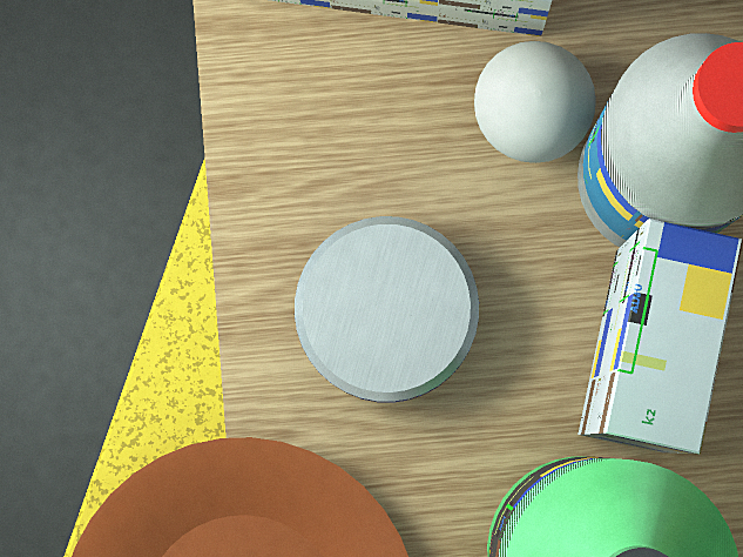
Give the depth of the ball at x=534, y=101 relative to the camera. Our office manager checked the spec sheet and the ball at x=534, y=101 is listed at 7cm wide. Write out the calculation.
Real size ≈ 7.0 cm (from the question)
Endpoints: (492, 59), (577, 144)
Size in the image = √((577 - 492)² + (144 - 59)²) = 120 px
Focal length ≈ 2400 px
Depth = focal length · real size / size in the image = 2400 · 7.0 / 120 = 140.0 cm
